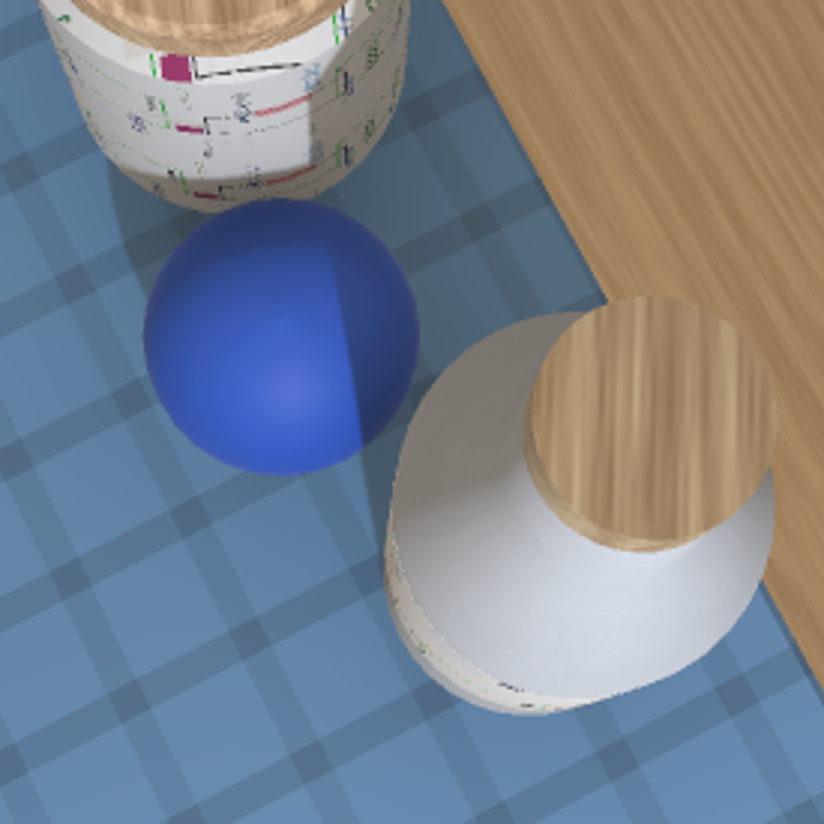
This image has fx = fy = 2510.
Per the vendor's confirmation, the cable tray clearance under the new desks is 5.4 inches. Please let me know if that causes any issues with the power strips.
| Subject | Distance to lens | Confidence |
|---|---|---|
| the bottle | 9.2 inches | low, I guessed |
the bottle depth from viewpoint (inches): 12
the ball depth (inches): 19.1
